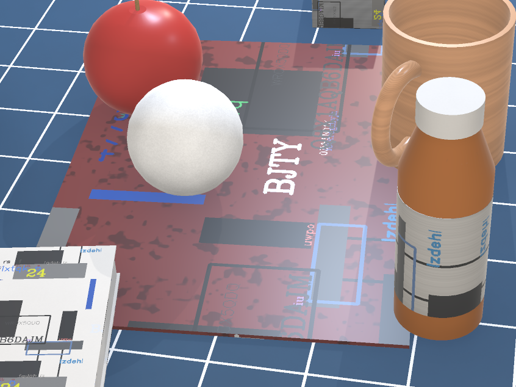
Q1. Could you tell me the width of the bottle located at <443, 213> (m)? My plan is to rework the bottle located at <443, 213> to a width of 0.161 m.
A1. 0.043 m.

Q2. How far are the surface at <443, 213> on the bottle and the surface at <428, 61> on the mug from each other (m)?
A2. 0.128 m.

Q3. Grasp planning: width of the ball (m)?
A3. 0.063 m.

